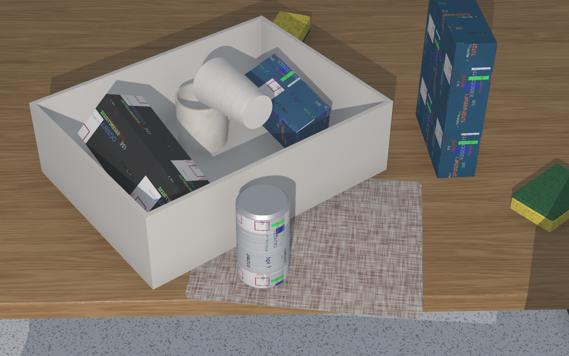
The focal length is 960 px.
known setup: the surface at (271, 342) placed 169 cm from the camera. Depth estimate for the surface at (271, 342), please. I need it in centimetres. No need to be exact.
169 cm
